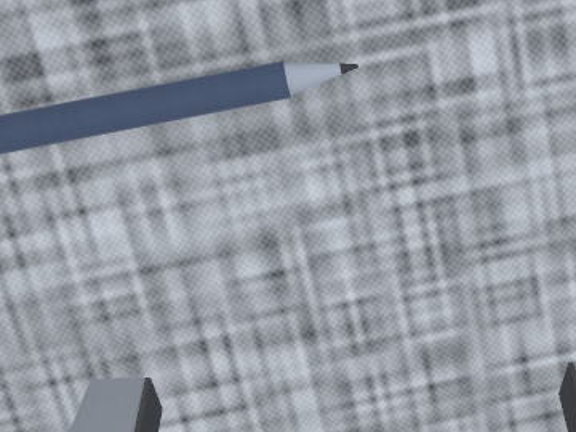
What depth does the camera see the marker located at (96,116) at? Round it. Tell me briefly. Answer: Roughly 22 centimeters.
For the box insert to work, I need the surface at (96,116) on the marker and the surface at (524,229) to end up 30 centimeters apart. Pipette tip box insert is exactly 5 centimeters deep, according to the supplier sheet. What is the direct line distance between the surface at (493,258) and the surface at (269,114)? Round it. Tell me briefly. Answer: 9 centimeters
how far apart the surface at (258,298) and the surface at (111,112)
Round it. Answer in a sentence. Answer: They're about 7 centimeters apart.
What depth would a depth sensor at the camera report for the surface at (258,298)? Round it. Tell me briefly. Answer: Around 25 centimeters.
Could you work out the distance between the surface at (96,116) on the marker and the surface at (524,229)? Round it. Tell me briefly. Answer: About 14 centimeters apart.
